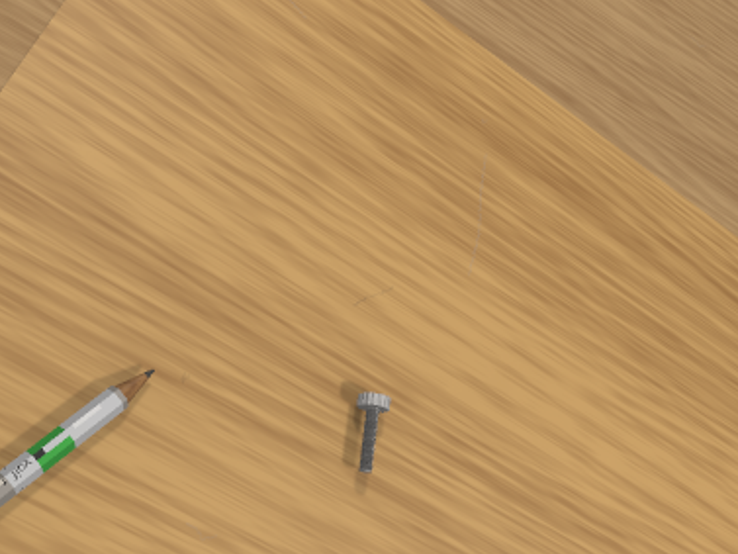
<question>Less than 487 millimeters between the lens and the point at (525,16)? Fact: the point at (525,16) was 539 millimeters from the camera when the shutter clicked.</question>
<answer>No.</answer>
